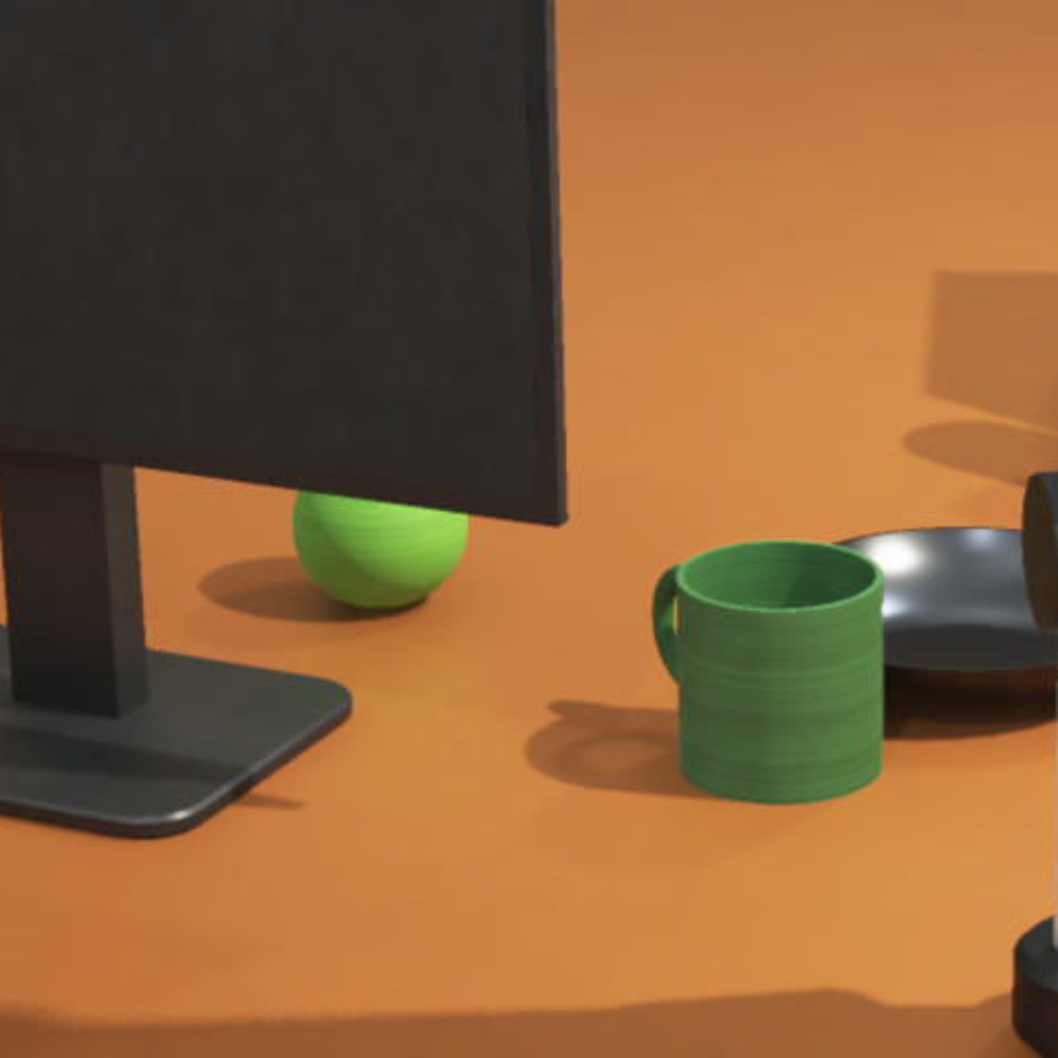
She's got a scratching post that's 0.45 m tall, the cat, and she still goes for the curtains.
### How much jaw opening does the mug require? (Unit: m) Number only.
0.09

